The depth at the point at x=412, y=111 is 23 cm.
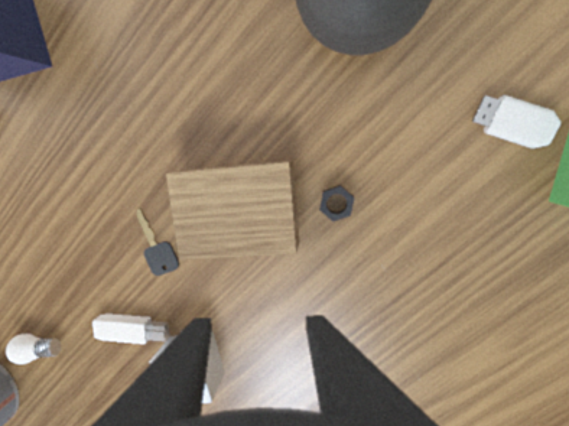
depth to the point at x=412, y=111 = 23 cm.
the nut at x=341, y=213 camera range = 24 cm.
